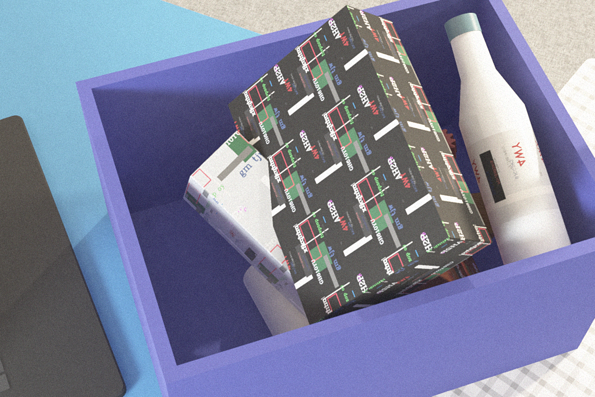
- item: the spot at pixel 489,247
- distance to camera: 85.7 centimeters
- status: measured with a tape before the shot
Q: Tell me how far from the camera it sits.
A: 85.7 centimeters
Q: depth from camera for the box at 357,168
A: 65.6 centimeters
